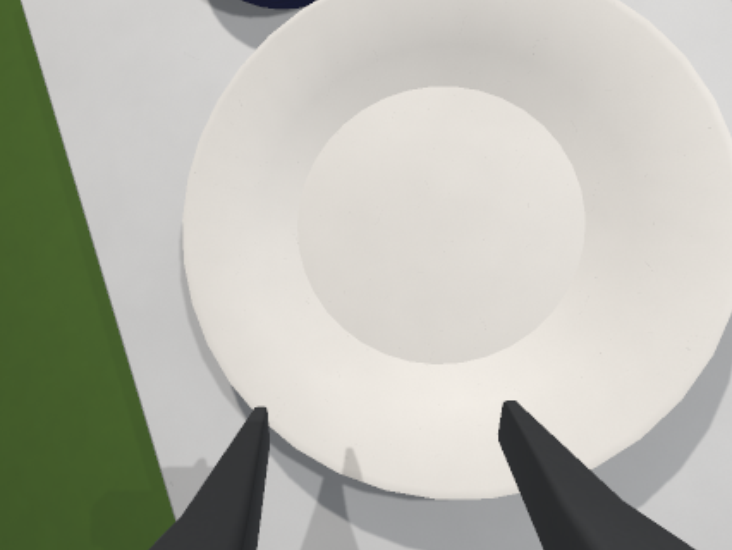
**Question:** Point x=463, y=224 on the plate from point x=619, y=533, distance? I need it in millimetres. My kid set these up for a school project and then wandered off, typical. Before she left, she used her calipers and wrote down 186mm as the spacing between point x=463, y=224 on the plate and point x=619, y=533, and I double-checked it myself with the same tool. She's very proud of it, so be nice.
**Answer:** 186mm

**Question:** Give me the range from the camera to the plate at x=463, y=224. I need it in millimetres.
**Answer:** 256mm

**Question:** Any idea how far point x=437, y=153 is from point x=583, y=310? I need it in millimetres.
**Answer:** 105mm

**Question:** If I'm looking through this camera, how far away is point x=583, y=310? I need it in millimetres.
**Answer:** 240mm

